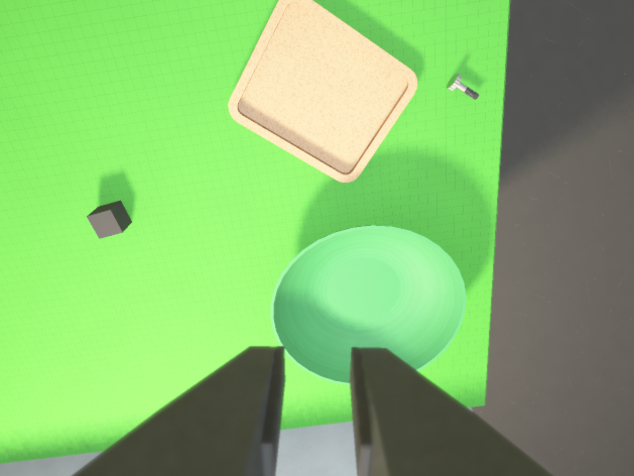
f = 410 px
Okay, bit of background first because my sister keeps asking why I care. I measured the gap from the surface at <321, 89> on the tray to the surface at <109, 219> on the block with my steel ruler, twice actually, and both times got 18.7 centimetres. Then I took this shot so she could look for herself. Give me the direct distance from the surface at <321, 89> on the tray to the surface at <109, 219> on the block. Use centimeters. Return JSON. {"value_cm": 18.7}
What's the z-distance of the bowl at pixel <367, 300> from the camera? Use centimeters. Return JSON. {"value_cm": 37.6}
